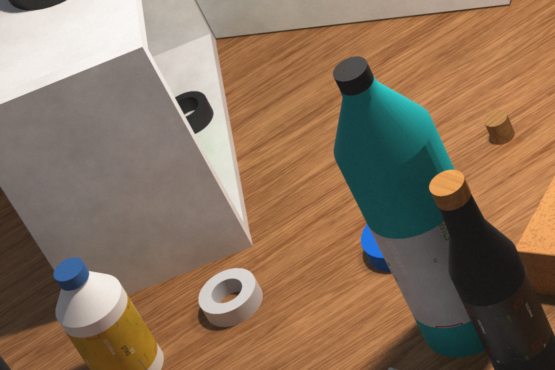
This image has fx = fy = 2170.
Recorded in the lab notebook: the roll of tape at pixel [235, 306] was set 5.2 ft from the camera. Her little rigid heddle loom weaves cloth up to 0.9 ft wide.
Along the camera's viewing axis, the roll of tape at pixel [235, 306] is 5.2 ft out.
